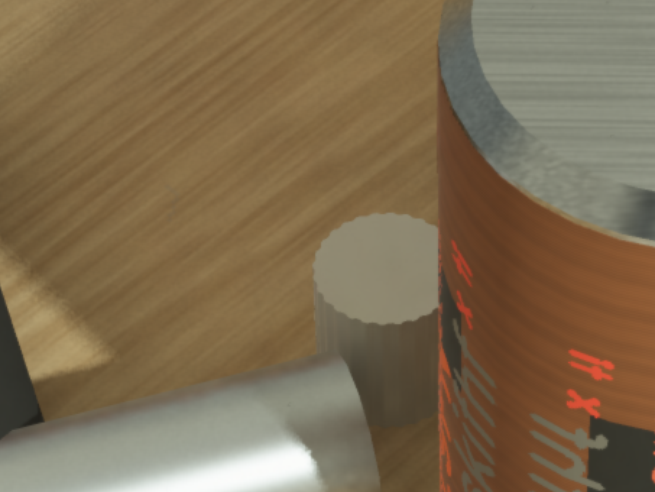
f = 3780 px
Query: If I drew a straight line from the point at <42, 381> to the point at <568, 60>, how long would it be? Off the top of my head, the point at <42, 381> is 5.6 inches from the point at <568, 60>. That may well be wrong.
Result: ~6 inches
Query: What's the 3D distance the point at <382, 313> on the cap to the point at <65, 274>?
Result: ~2.5 inches
